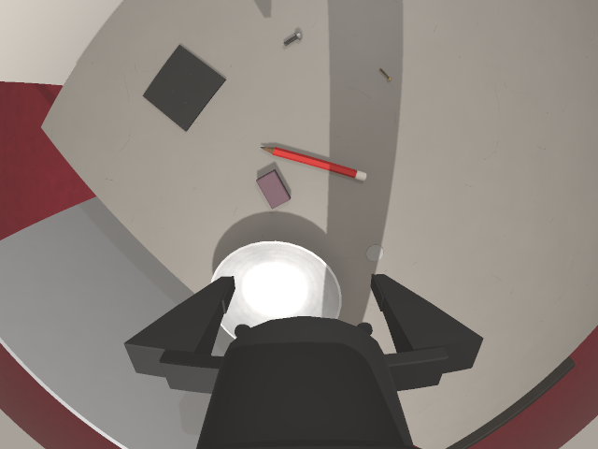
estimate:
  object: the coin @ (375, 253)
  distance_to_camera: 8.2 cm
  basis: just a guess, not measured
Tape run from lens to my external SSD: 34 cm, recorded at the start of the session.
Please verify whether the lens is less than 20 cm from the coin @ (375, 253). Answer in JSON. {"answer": false}
